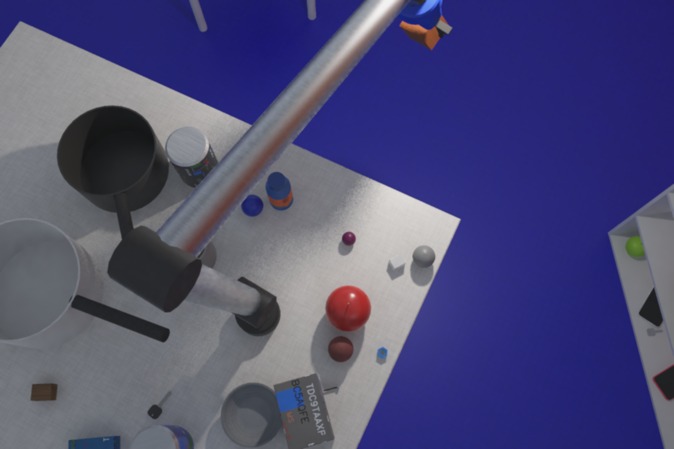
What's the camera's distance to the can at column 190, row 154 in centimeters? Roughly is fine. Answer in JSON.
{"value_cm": 109}

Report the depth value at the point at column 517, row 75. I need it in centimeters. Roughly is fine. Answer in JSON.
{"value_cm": 219}

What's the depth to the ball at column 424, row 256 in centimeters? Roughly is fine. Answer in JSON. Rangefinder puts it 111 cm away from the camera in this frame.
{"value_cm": 111}

